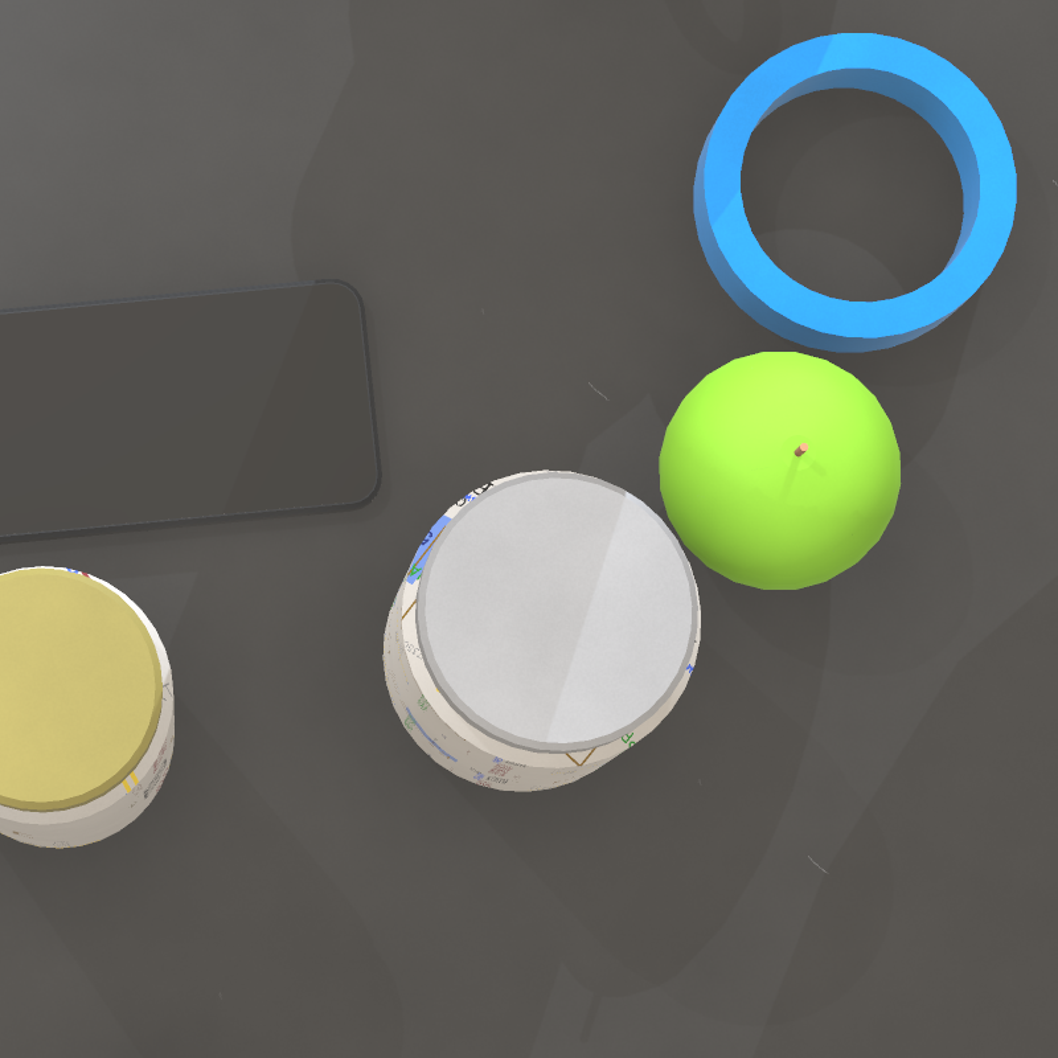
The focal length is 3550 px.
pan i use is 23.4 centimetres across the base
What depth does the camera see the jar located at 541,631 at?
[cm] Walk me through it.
Real size ≈ 8.5 cm
Edge pixels: (448, 510), (626, 747)
Apparent size = √((626 - 448)² + (747 - 510)²) = 296 px
Distance = focal length × real size / apparent size = 3550 × 8.5 / 296 = 101.9 cm
